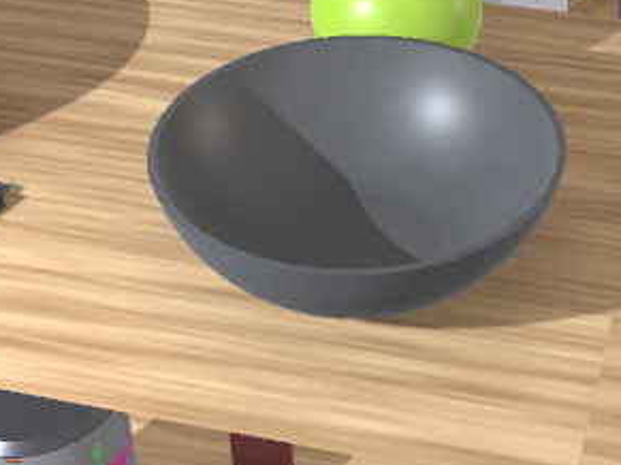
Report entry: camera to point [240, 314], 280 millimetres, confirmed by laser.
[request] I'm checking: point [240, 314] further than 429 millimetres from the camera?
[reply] Nope
